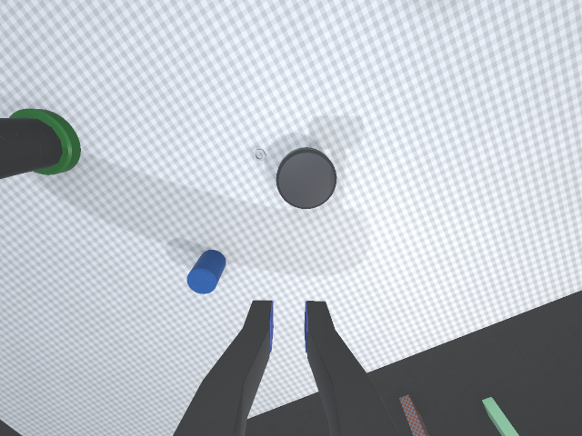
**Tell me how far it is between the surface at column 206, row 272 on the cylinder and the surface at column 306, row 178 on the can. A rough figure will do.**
~0.2 meters

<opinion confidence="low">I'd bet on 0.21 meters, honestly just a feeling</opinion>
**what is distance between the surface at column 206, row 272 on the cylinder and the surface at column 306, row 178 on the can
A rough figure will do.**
~0.2 meters

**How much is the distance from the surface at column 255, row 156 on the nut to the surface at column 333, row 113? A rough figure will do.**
~0.12 meters

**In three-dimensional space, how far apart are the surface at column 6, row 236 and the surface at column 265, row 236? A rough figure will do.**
~0.43 meters

